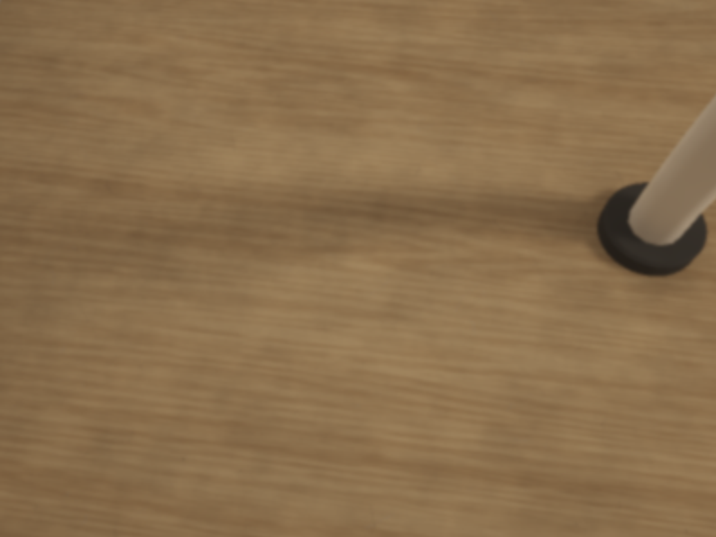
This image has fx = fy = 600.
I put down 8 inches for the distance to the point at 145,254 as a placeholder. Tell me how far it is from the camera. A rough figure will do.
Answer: Maybe 22 inches.
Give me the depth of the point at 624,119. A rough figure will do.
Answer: 24 inches.
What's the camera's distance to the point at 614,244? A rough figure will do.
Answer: It's 21 inches away.
